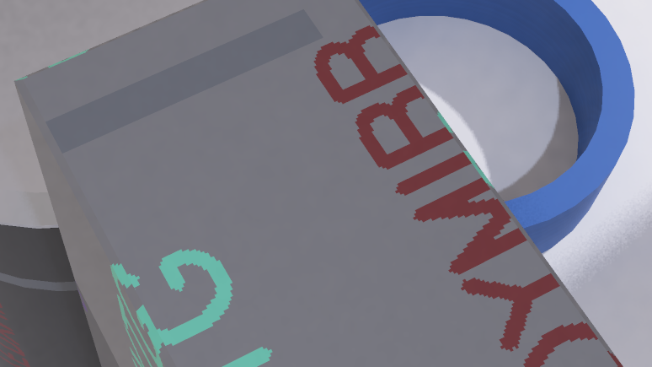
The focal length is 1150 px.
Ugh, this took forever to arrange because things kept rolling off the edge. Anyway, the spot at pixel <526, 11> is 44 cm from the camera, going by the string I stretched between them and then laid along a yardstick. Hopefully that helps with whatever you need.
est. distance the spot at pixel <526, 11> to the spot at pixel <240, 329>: 32 cm
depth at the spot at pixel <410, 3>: 45 cm
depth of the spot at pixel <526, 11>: 44 cm
